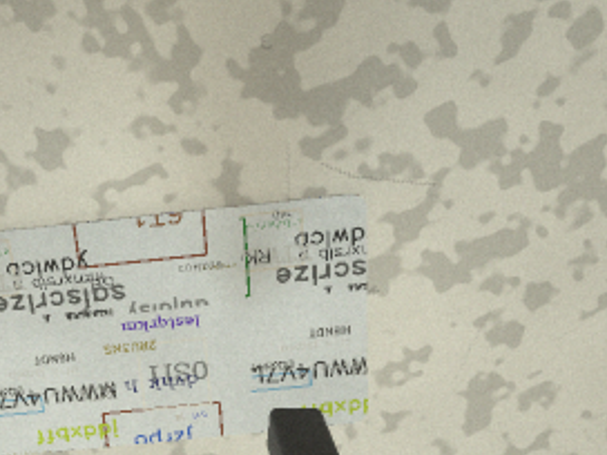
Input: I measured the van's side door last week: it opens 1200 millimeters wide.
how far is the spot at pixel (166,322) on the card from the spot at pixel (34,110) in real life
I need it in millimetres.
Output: 52
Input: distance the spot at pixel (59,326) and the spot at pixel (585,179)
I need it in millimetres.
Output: 110
